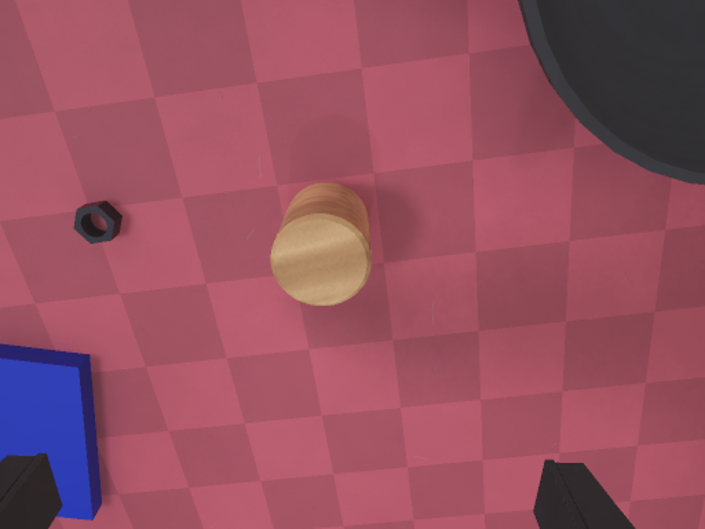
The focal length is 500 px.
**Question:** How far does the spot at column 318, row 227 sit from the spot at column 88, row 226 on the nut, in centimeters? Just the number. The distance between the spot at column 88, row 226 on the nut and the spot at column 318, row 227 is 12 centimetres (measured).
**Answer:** 12

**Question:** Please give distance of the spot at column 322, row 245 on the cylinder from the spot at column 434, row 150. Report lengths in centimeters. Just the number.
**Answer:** 7.3

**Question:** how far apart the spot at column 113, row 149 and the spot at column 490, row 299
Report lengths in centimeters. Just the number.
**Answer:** 19

